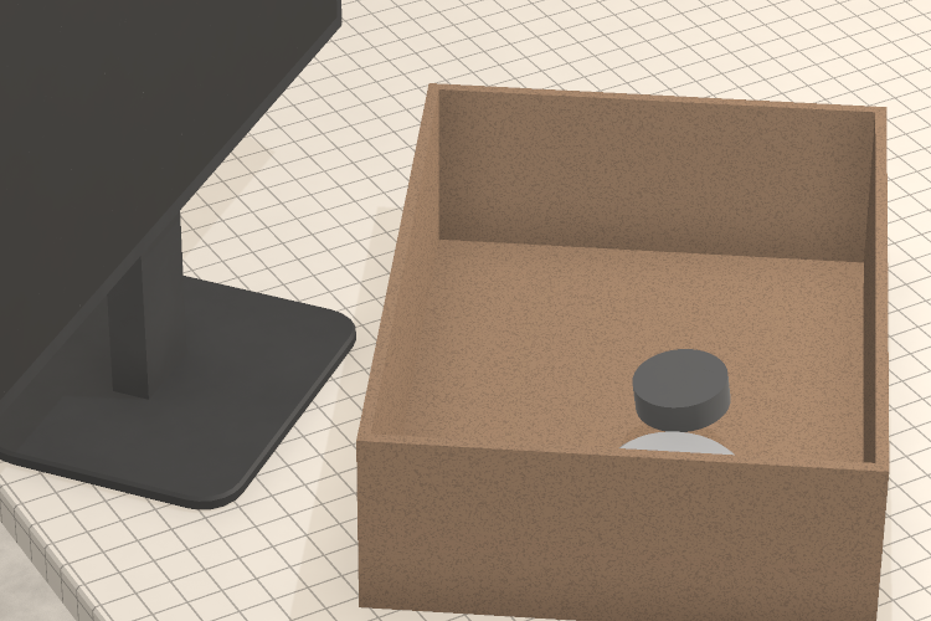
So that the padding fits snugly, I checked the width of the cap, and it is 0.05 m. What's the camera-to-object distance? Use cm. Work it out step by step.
Physical span = 5.0 cm, as given
Opposite edges: (635, 395), (728, 385)
Apparent span = sqrt((728 - 635)^2 + (395 - 385)^2) = 94 px
Focal length: about 3600 px
Depth = focal length * physical span / apparent span = 3600 * 5.0 / 94 = 191.5 cm
